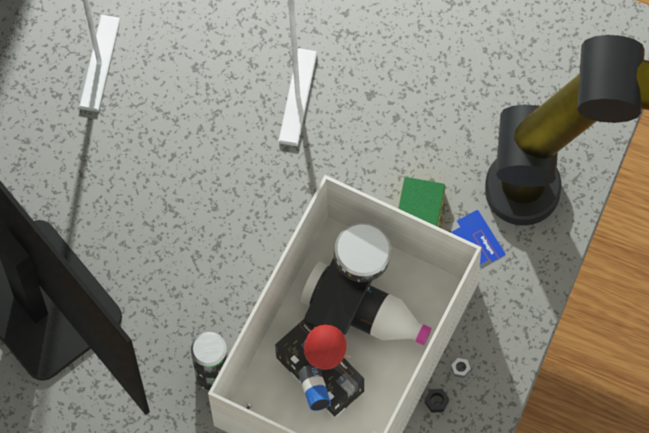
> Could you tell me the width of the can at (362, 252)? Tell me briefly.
I'd estimate 0.08 m.
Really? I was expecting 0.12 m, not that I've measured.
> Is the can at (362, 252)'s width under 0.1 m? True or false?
True.
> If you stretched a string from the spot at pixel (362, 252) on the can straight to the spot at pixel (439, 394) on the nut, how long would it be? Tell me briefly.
0.25 m or so.
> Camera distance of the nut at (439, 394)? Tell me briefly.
About 4.62 m.
